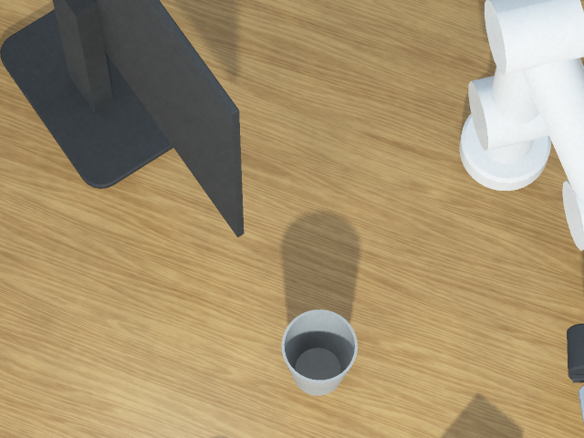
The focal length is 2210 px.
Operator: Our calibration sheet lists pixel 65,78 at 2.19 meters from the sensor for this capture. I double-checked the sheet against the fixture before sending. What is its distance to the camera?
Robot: 2.19 meters.
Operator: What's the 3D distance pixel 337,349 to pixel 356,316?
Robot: Approximately 0.05 meters.
